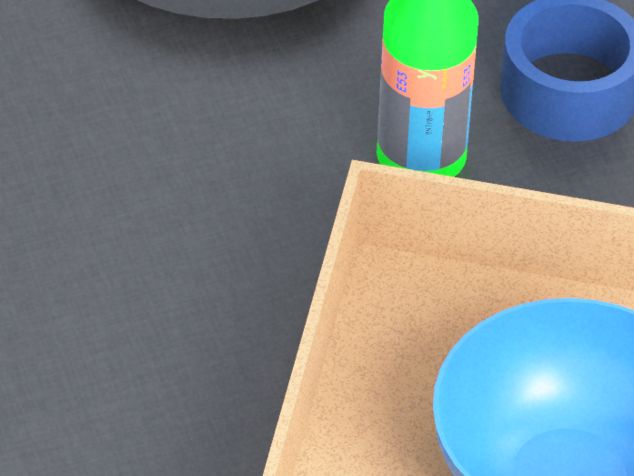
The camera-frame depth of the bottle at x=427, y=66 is 198 cm.
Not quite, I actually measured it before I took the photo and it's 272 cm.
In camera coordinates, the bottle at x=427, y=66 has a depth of 272 cm.
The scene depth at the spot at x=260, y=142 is 287 cm.
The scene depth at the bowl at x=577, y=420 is 264 cm.
